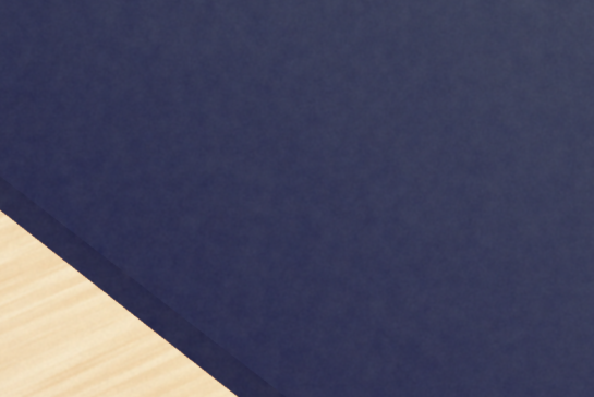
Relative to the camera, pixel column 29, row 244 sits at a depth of 656 mm.
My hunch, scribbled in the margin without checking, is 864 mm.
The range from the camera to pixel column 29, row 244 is 656 mm.
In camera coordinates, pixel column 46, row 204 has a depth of 441 mm.
